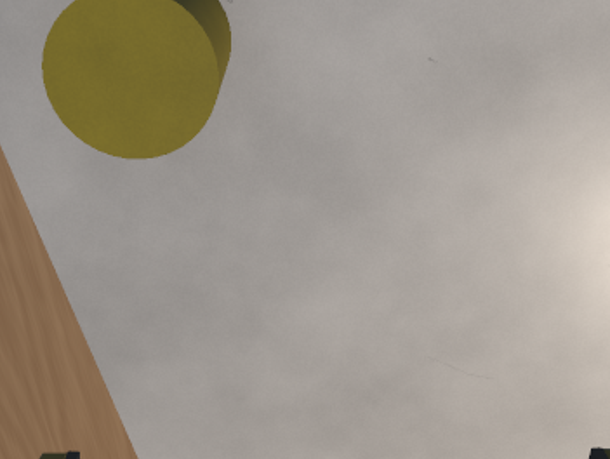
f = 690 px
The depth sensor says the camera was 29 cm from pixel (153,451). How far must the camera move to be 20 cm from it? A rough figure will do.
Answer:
9 cm
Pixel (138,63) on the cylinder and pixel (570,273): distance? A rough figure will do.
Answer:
18 cm
